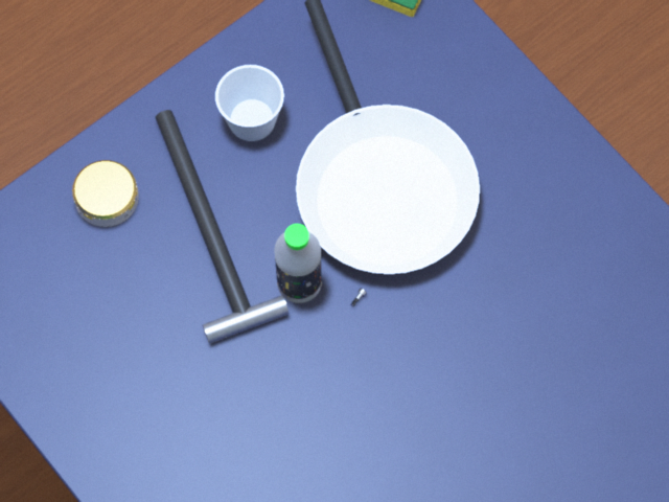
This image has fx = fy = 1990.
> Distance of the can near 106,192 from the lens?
It's roughly 2.62 m from the lens.
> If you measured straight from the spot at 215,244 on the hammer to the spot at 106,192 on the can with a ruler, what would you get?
Straight line: 0.16 m.
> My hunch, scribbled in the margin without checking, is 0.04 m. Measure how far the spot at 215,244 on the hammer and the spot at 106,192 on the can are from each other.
About 0.16 m apart.
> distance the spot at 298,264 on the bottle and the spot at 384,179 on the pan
Around 0.24 m.
